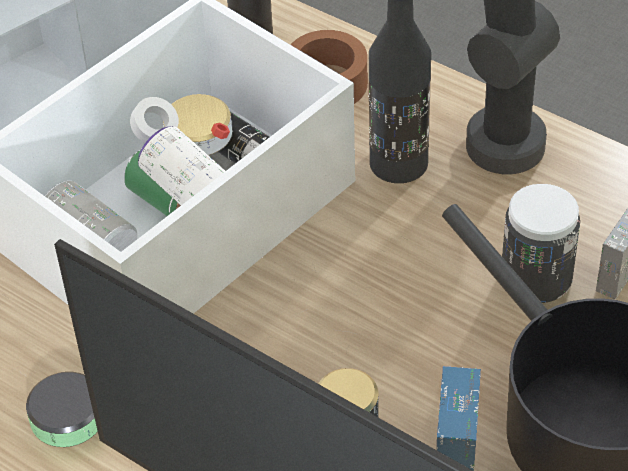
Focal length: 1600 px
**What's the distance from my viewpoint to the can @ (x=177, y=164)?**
1.9m

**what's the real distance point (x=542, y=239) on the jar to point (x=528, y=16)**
0.27m

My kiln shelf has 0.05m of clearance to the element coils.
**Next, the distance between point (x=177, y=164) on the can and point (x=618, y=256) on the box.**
0.53m

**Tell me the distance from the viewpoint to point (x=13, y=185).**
1.83m

